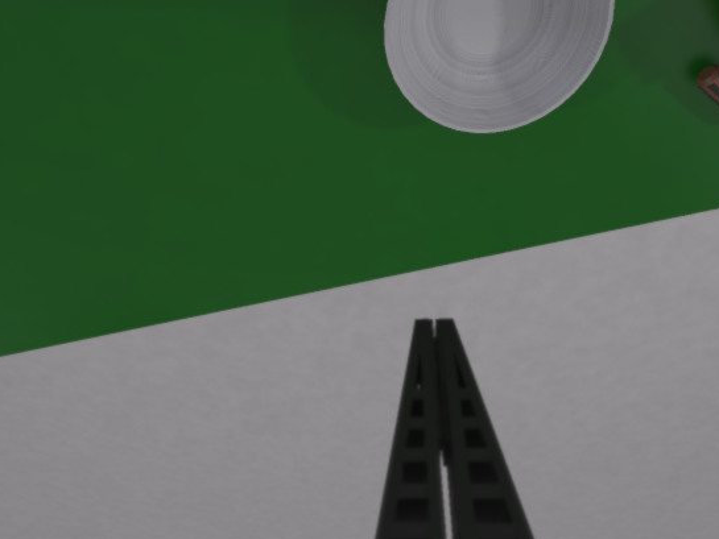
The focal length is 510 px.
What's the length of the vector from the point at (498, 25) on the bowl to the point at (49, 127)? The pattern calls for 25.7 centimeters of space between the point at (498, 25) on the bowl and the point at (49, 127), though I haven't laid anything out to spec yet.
39.8 centimeters
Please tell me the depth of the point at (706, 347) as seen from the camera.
185.7 centimeters
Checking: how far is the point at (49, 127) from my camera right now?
46.7 centimeters
